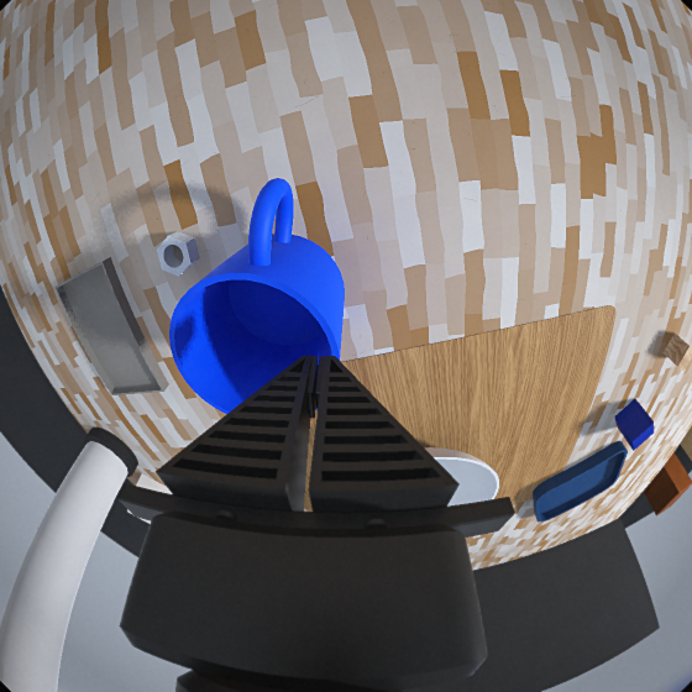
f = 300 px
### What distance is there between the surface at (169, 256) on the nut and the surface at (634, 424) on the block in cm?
50.9

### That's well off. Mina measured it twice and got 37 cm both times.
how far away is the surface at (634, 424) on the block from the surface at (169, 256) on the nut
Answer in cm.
37

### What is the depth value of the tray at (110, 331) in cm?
15.8

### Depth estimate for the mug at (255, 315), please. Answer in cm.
15

